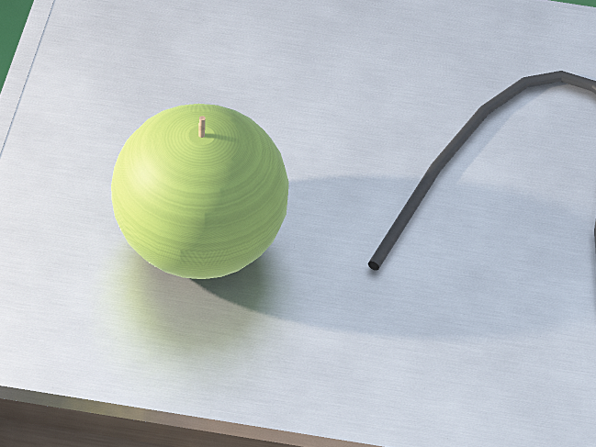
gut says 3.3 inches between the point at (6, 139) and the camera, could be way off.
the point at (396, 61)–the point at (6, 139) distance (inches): 7.4
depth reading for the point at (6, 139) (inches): 35.3
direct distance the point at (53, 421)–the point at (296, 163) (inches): 6.3
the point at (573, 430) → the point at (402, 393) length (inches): 2.8
